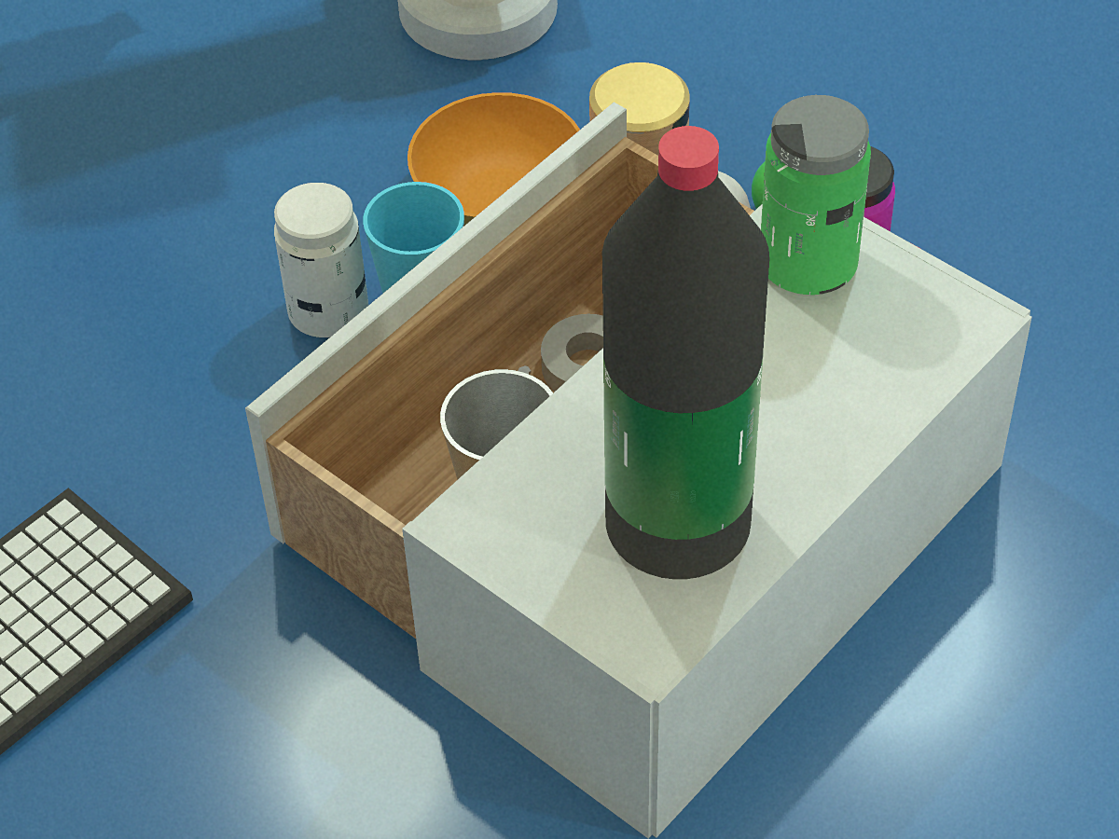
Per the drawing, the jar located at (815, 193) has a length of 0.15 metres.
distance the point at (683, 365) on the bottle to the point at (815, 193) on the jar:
0.29 metres
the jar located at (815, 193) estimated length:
0.15 metres
